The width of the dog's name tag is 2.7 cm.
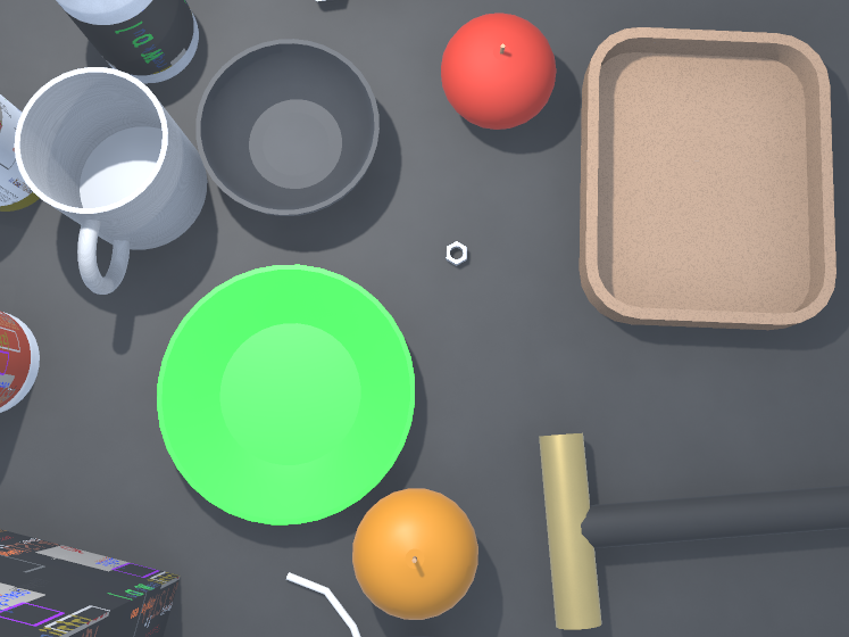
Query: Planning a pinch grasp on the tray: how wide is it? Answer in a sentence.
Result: I'd put it at 15.7 cm.
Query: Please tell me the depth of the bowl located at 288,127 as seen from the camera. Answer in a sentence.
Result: That's 68.7 cm.
